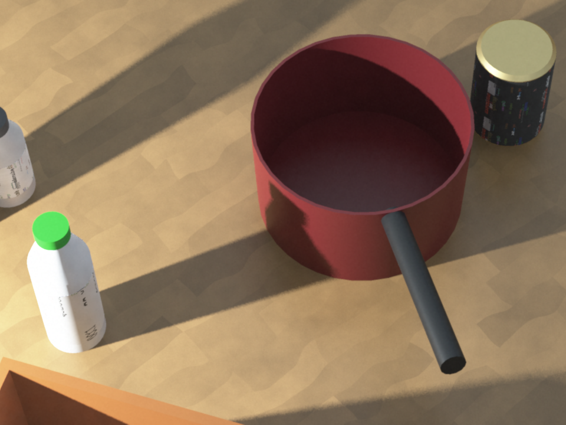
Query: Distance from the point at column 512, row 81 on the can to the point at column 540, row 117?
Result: 0.08 m.
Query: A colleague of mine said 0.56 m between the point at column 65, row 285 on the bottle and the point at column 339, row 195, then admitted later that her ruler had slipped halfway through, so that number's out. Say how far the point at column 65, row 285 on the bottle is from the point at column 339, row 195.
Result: 0.3 m.
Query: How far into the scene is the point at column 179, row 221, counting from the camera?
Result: 1.56 m.
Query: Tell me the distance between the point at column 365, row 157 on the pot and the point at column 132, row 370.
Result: 0.31 m.
